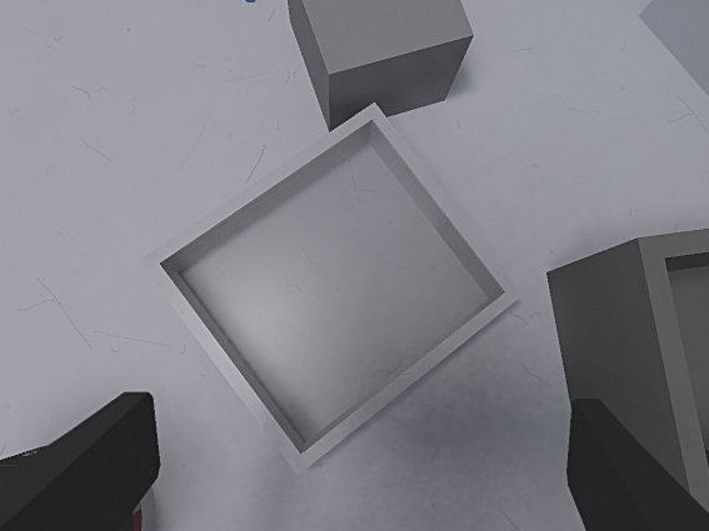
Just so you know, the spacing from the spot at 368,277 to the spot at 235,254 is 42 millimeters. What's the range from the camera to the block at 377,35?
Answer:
154 millimeters
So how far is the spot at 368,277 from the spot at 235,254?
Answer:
42 millimeters
